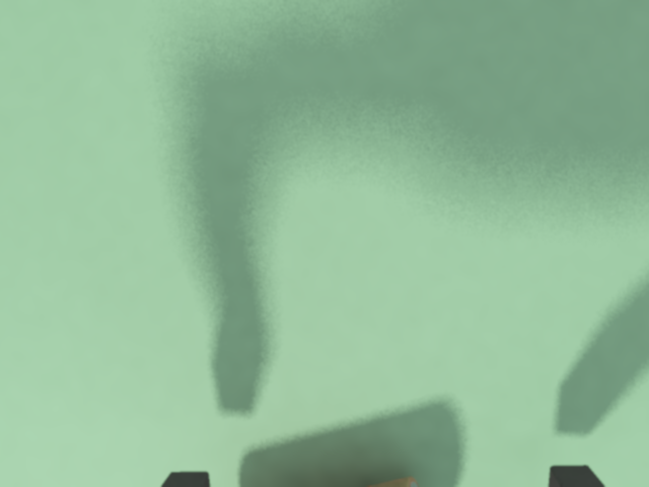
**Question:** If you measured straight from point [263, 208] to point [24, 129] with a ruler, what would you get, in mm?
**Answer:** 51

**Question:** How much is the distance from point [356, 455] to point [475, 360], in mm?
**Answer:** 40

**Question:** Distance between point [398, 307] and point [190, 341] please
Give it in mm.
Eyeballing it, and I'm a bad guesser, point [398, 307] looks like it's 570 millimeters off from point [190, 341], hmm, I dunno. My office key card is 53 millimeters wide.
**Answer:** 50

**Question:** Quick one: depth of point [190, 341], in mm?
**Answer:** 111

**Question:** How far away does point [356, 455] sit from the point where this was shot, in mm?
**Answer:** 116

